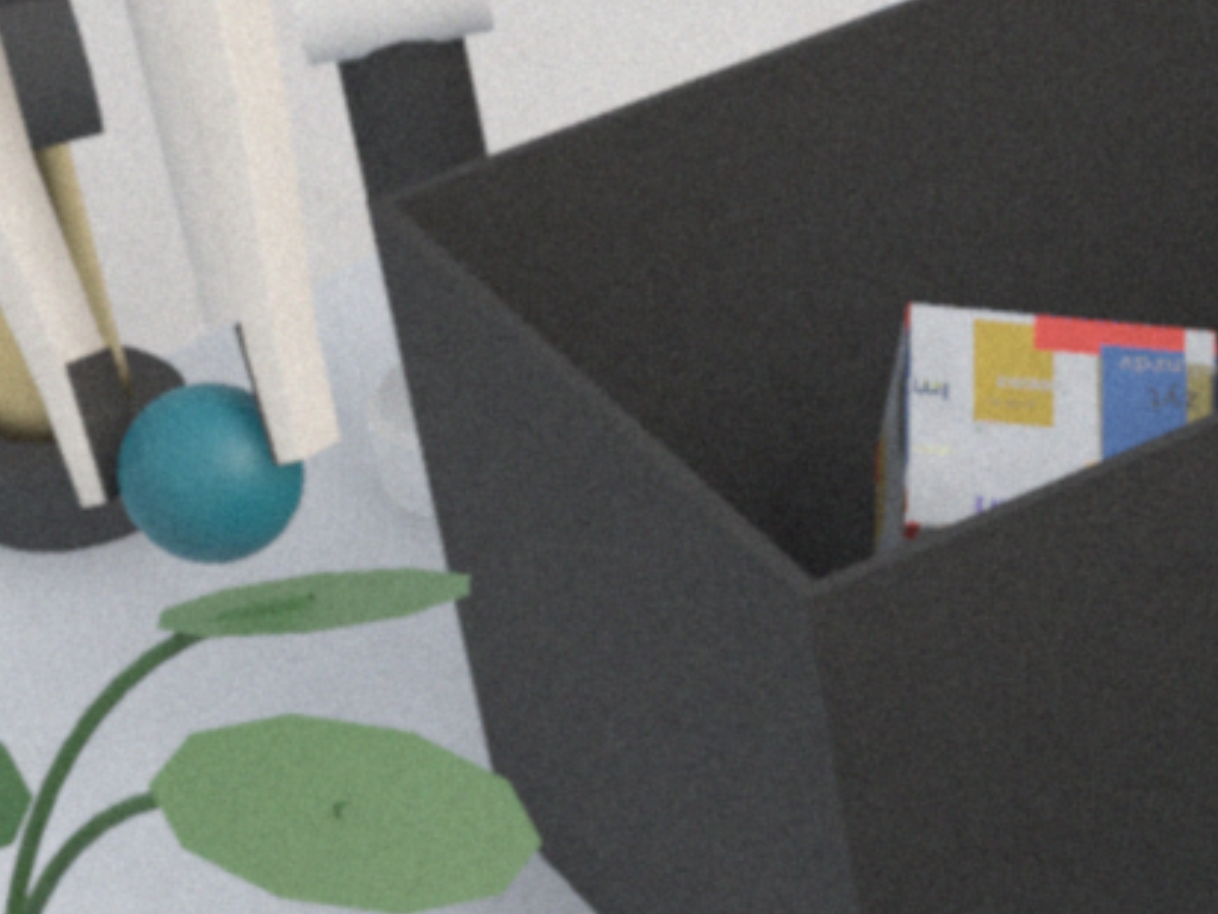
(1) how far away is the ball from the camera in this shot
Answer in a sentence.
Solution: It's about 114.7 centimeters away.
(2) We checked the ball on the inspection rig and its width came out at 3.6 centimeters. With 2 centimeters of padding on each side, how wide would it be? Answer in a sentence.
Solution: Going by the figure you gave, it's 7.6 centimeters.
